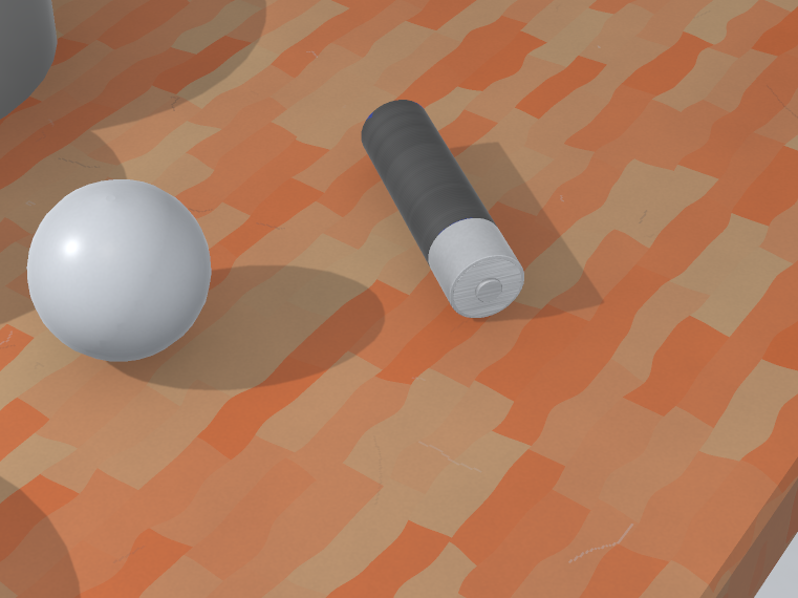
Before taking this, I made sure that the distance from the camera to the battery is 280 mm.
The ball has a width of 29 mm.
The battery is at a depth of 280 mm.
